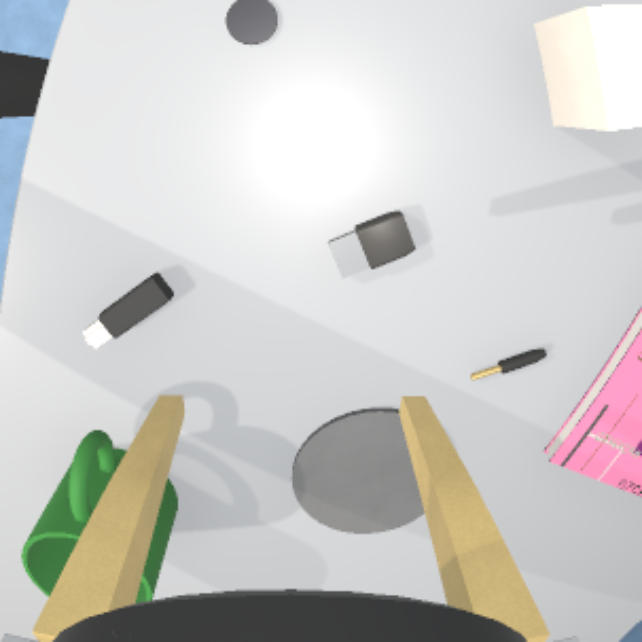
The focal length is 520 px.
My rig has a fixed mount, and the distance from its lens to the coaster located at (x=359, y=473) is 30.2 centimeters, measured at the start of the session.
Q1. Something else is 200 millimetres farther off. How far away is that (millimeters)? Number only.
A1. 502

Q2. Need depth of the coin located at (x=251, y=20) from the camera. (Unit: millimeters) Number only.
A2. 207

